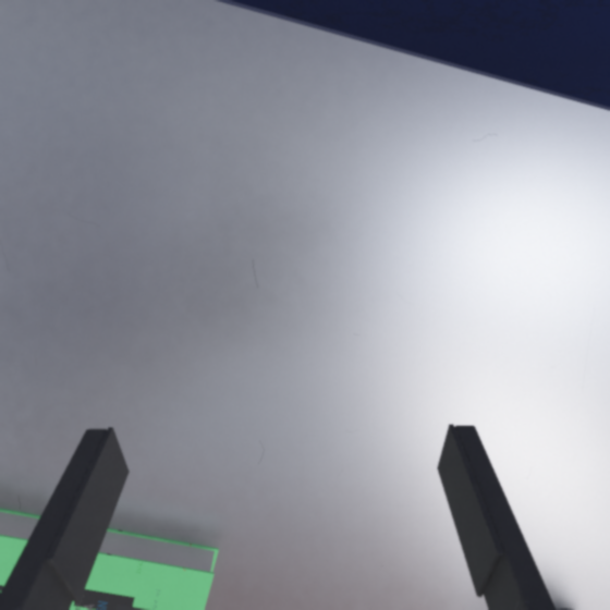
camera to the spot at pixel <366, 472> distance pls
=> Around 0.242 metres.
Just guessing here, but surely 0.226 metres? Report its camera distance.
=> Maybe 0.242 metres.
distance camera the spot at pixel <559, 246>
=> I'd say 0.207 metres.
